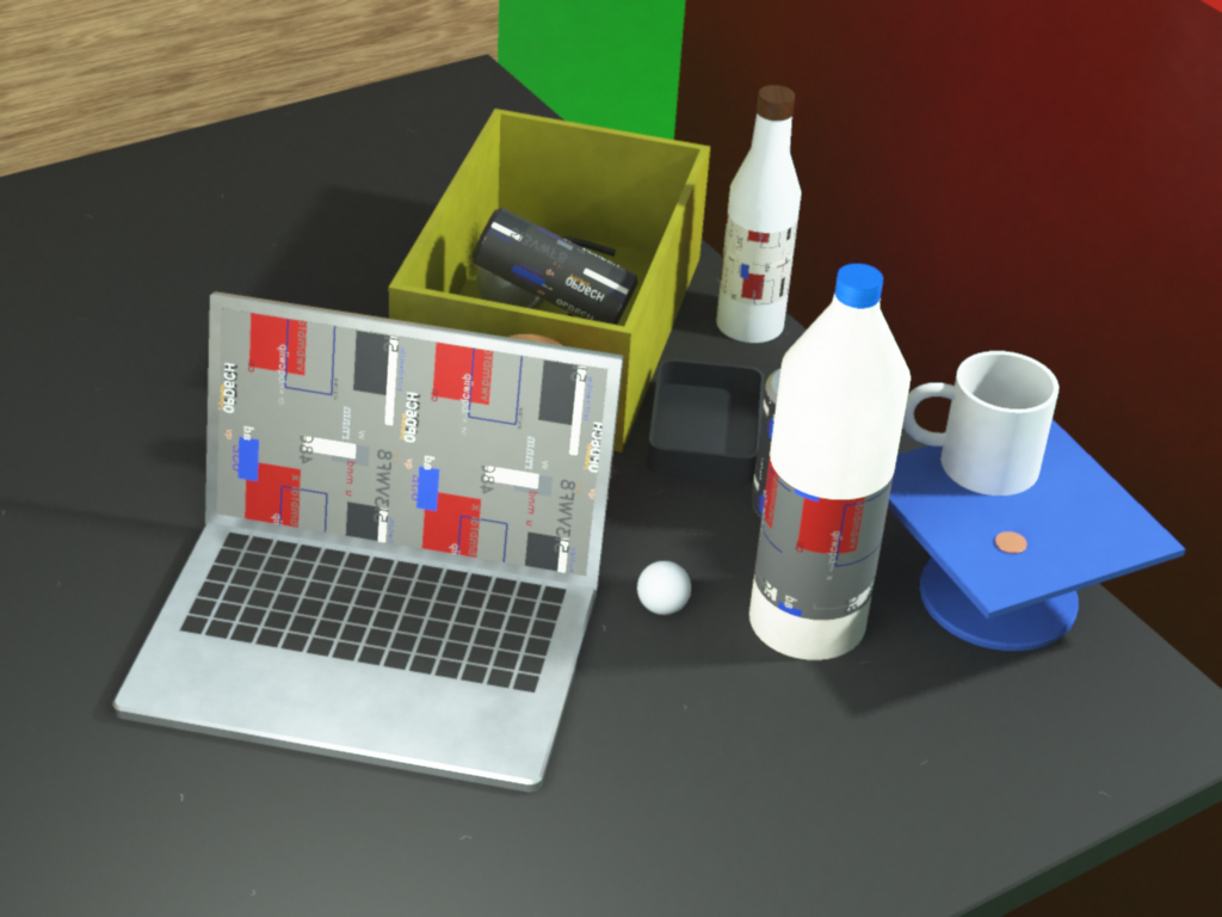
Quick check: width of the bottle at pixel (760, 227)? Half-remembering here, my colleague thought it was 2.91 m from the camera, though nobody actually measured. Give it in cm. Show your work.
Distance ≈ 181.7 cm
Opposite edges: (727, 209), (796, 218)
Span in pixels = √((796 - 727)² + (218 - 209)²) = 70 px
Focal length ≈ 2140 px
Physical span = distance · span in pixels / focal length = 181.7 · 70 / 2140 = 5.9 cm
